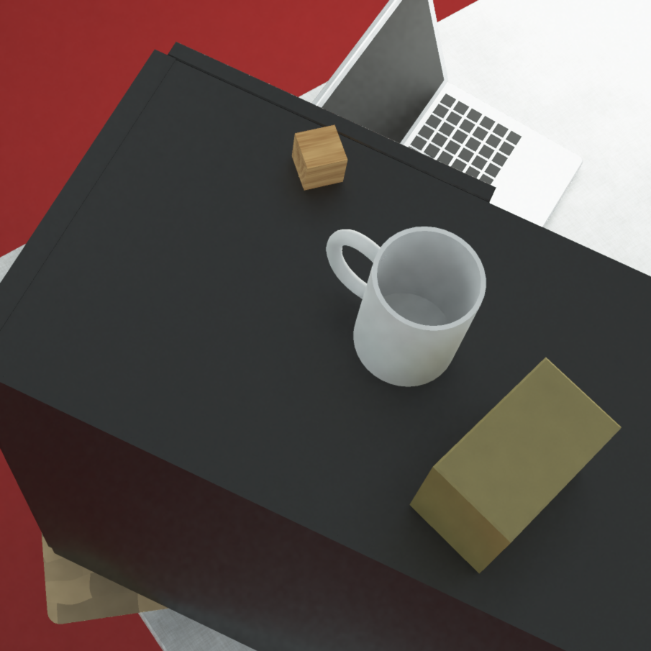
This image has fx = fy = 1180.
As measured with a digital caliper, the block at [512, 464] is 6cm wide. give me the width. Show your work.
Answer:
Physical span = 6.0 cm, as given
Answer: 6.0 cm
